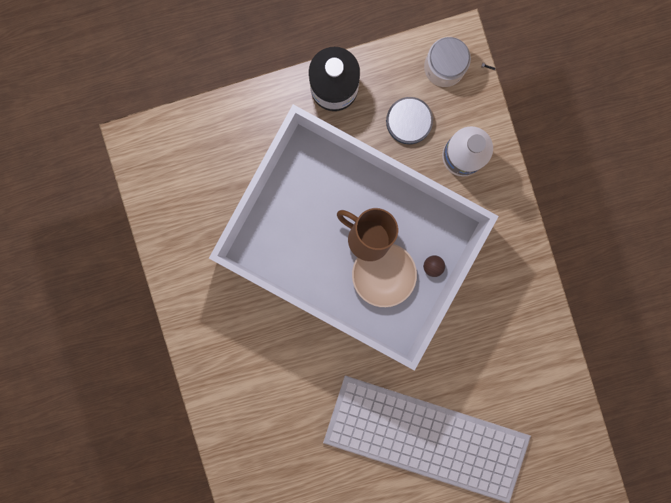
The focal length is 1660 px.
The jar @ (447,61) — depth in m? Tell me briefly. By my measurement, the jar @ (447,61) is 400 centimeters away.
4 metres, as you mentioned.
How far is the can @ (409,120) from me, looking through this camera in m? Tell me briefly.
4.15 metres.
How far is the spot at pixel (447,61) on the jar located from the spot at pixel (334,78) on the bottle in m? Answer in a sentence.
I get 0.34 metres.
